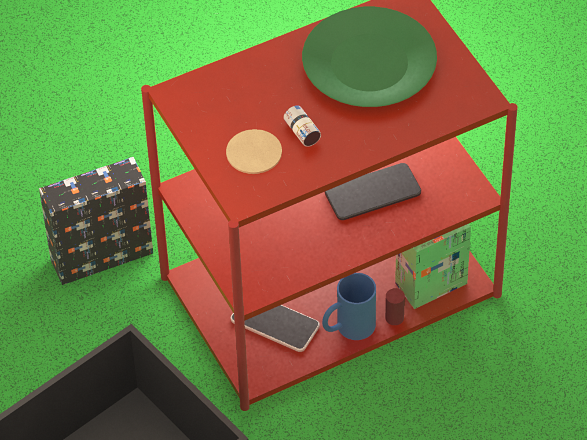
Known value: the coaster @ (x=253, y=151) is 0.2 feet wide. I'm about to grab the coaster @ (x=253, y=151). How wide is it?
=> 0.2 feet
